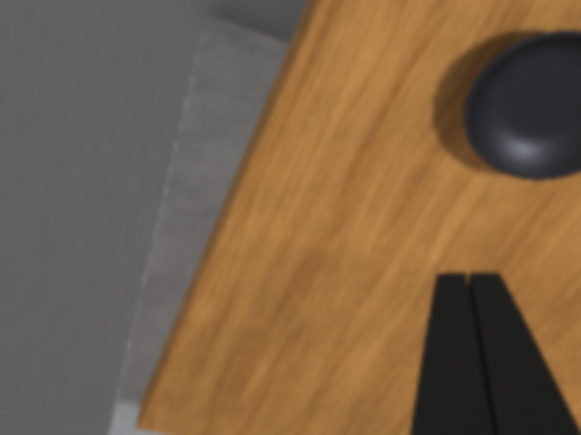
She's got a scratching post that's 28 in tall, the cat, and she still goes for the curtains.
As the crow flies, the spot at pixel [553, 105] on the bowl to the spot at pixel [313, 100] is 5.4 in.
